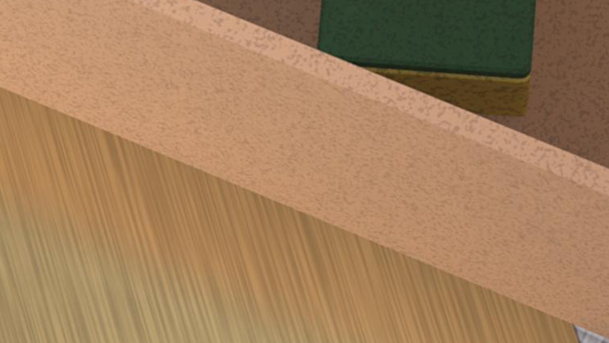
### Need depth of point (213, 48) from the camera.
Depth: 95.7 centimeters.

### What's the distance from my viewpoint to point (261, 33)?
Approximately 94.6 centimeters.

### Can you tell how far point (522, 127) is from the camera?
Around 106 centimeters.

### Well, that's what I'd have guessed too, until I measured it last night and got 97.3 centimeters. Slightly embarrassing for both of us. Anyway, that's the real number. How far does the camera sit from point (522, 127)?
It's 97.3 centimeters, as stated.

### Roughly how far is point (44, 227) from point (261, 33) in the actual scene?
Straight line: 12.5 centimeters.

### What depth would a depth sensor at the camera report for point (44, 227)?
The depth is 97.1 centimeters.

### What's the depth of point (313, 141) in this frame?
91.2 centimeters.

